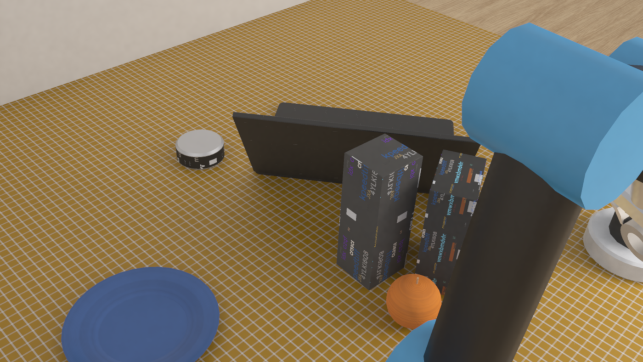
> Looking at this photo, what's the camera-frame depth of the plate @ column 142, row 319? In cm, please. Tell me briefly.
I'd estimate 83.9cm.
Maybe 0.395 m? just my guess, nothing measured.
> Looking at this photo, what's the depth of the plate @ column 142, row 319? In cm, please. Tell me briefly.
I'd estimate 83.9cm.
